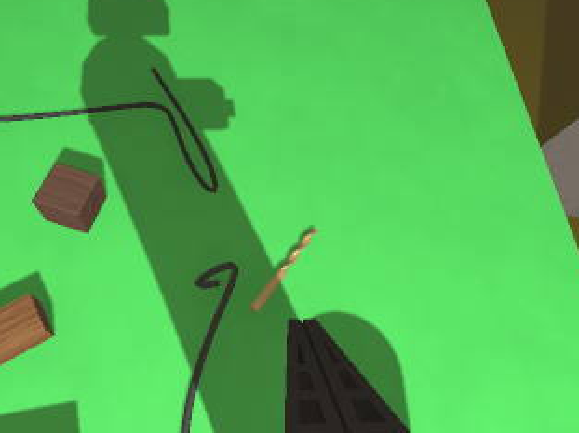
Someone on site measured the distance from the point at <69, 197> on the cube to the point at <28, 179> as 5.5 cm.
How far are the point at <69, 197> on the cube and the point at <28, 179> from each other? Straight line: 5.5 cm.
